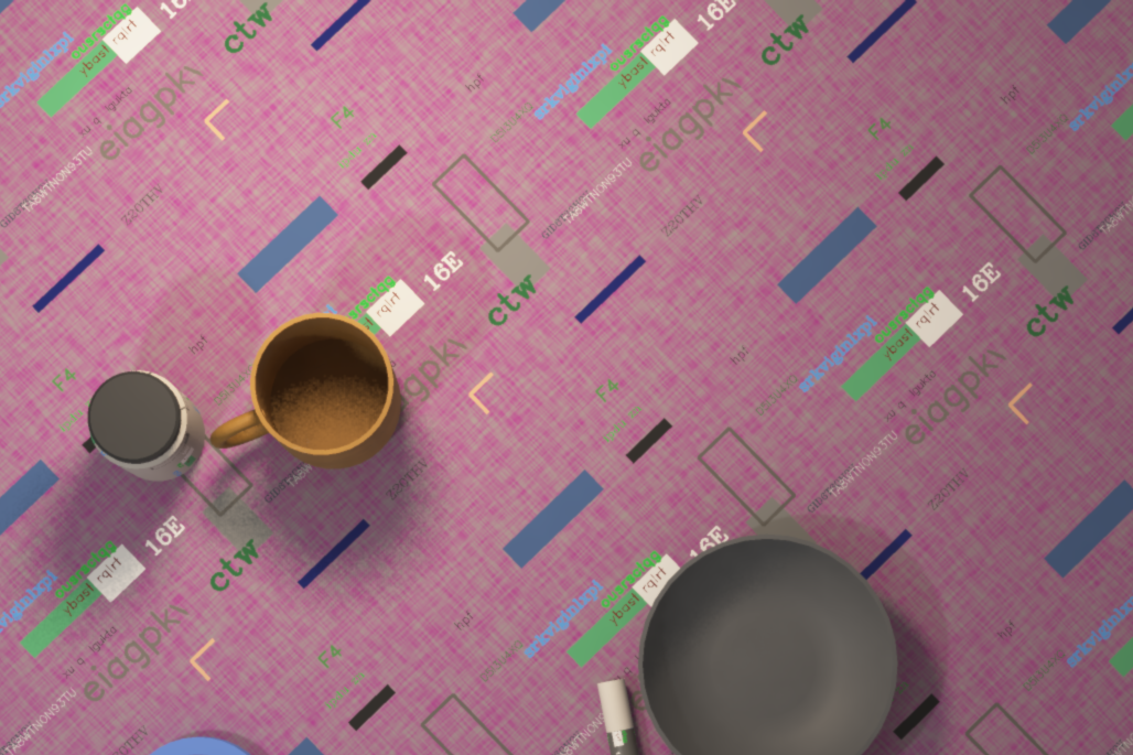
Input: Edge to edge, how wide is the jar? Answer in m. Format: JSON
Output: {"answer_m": 0.06}
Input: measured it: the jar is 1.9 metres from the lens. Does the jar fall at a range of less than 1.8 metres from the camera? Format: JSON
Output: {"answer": false}
